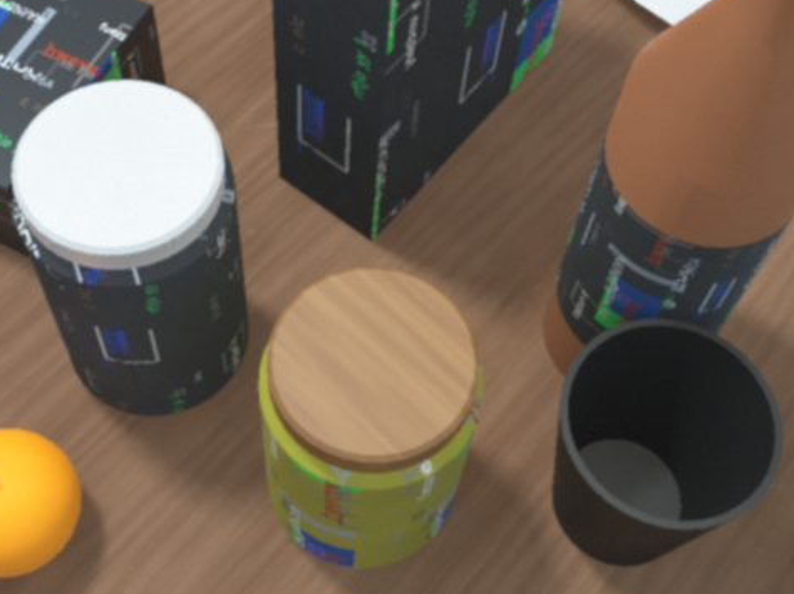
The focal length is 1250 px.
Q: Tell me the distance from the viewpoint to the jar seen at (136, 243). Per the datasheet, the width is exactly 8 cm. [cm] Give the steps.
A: Actual span = 8.0 cm (from the question)
Opposite edges: (40, 285), (237, 208)
Span in pixels = sqrt((237 - 40)**2 + (285 - 208)**2) = 212 px
Depth = focal length * actual span / span in pixels = 1250 * 8.0 / 212 = 47.2 cm
